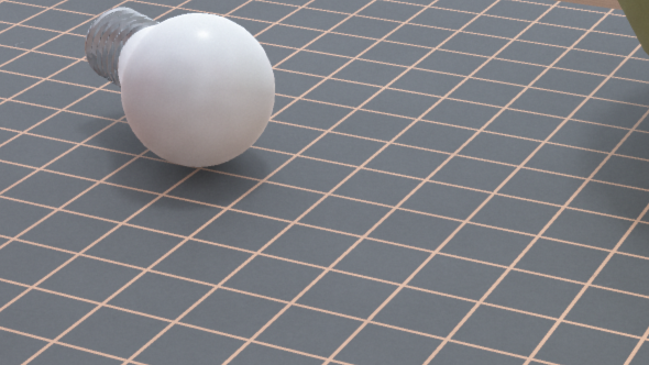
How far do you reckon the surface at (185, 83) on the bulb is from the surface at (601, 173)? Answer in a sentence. They're about 2.5 inches apart.
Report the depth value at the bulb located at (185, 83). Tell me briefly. Maybe 9.7 inches.
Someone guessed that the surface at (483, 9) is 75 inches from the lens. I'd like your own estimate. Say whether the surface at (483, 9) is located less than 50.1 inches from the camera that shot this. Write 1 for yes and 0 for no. 1
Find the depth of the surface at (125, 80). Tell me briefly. Looks like 9.9 inches.
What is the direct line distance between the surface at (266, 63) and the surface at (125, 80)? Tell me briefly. 0.8 inches or so.
